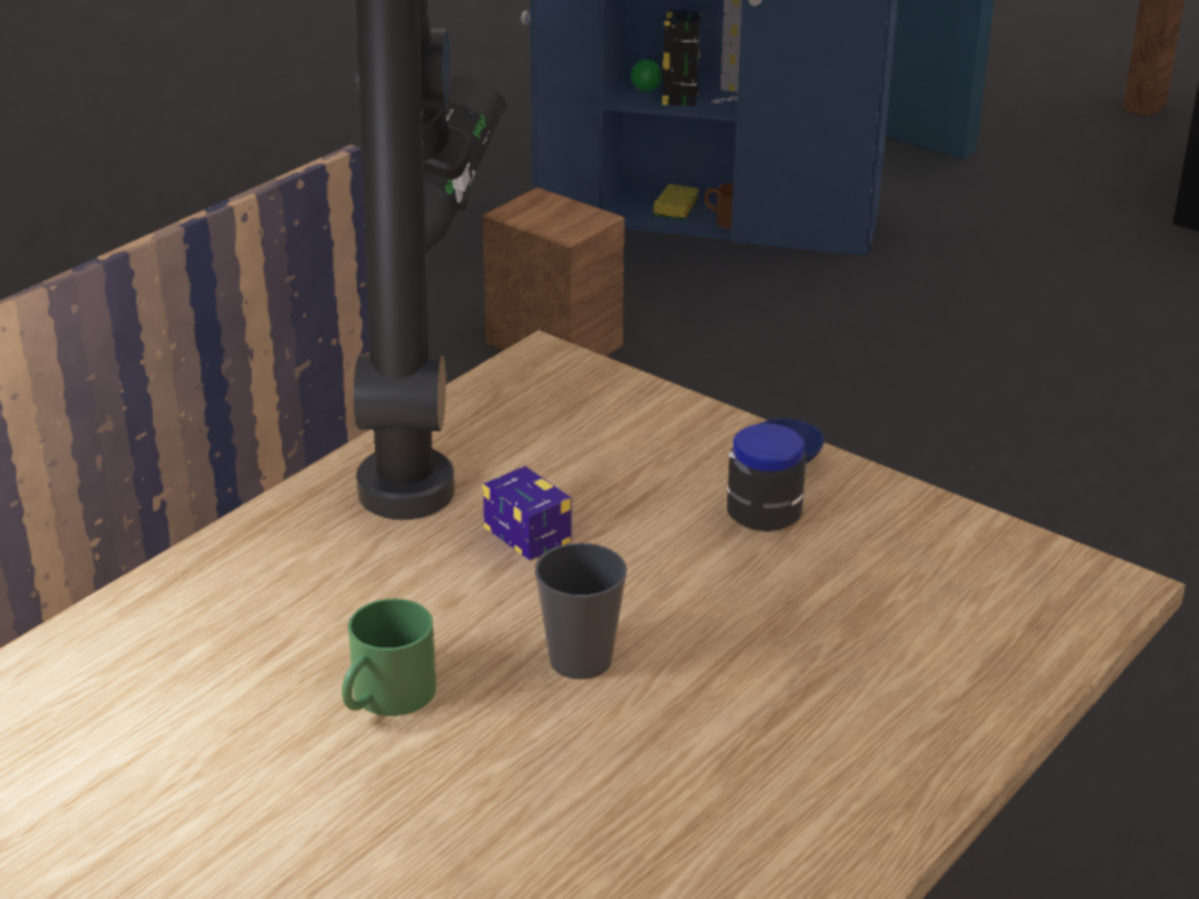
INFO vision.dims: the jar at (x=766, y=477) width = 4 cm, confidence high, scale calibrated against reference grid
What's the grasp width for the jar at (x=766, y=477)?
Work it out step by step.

Real span = 4.0 cm (given)
No estimate is needed, so the answer is 4.0 cm.
